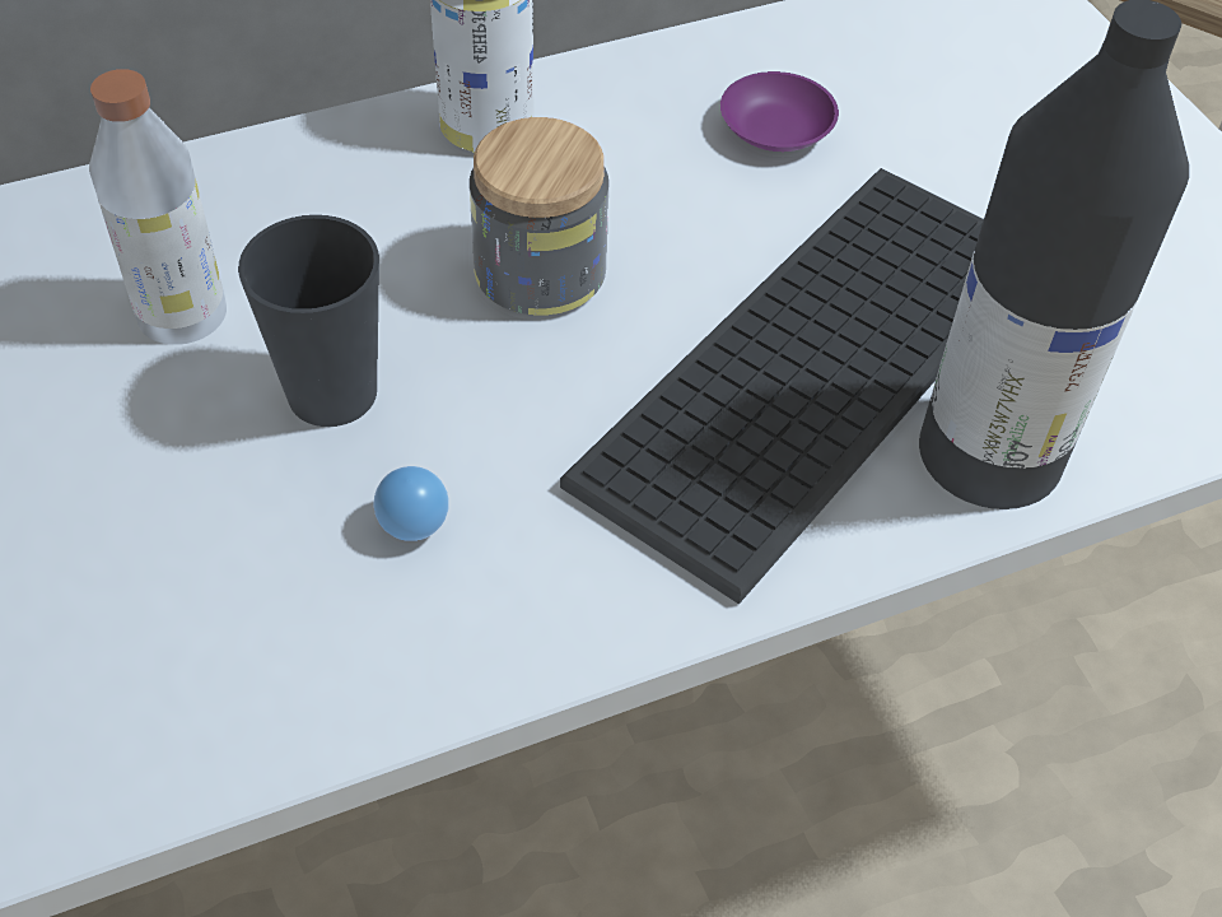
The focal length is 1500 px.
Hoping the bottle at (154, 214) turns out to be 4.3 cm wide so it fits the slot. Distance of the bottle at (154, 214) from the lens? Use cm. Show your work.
Actual size ≈ 5.7 cm
Edge pixels: (104, 221), (198, 191)
Size in pixels = √((198 − 104)² + (221 − 191)²) = 99 px
Depth = focal length × actual size ÷ size in pixels = 1500 × 5.7 ÷ 99 = 86.4 cm
